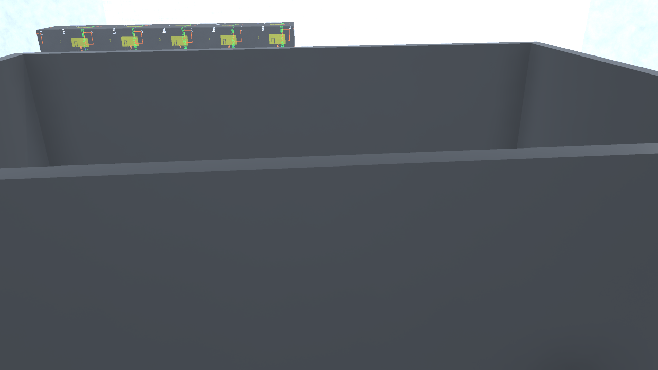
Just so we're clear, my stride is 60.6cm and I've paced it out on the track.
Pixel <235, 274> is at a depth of 22.5cm.
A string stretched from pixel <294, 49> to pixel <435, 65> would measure 16.5cm.
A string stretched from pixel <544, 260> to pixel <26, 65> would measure 55.9cm.
